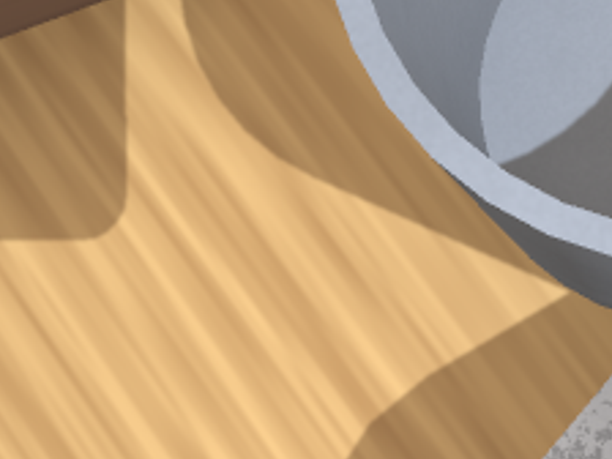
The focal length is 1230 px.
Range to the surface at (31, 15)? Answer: approx. 8.2 in
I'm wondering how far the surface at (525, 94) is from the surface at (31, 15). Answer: approx. 3.2 in
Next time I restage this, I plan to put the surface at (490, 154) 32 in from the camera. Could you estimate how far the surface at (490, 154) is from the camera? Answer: approx. 7.2 in
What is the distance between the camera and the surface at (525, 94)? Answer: approx. 7.2 in
